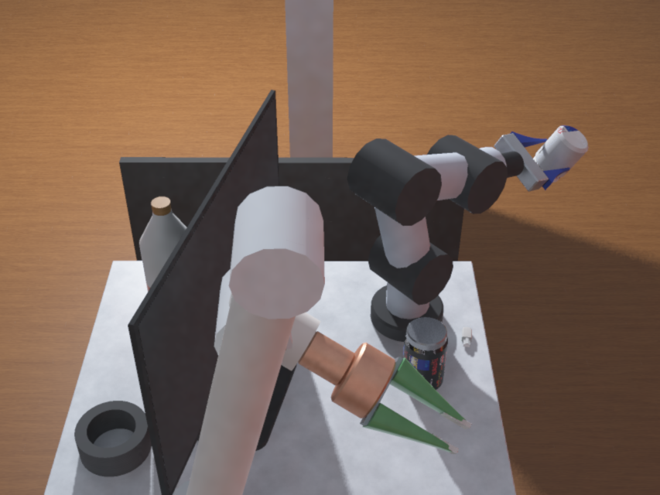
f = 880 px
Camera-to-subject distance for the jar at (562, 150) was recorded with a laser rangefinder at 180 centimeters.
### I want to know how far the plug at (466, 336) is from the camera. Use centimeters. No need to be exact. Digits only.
170

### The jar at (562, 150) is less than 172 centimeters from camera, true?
no

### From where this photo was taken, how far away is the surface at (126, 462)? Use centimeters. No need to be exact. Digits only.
146

